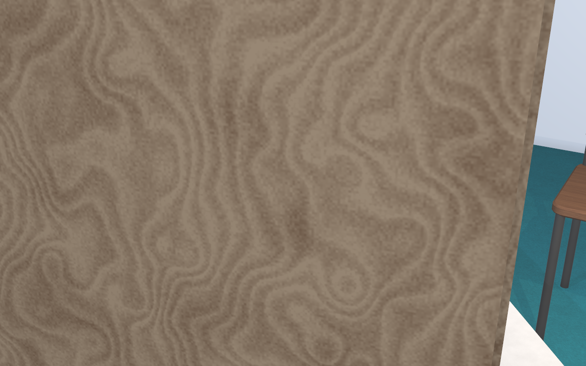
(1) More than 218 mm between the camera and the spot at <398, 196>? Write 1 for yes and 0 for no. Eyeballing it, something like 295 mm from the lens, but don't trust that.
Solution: 1
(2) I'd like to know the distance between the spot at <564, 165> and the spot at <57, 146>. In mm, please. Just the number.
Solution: 3560
